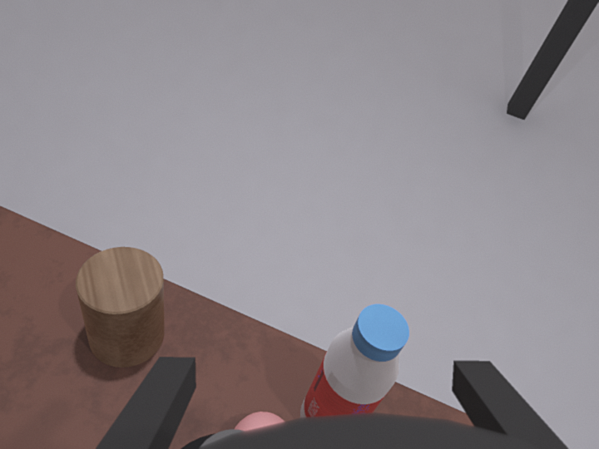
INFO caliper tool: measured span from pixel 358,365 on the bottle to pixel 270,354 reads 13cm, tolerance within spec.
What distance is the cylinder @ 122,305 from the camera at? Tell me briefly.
The depth is 31.9cm.

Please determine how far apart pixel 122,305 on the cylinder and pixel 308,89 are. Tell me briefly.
I get 173.6cm.

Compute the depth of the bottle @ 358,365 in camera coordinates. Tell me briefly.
The depth is 28.6cm.

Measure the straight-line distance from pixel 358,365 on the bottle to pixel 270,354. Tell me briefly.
I get 13cm.

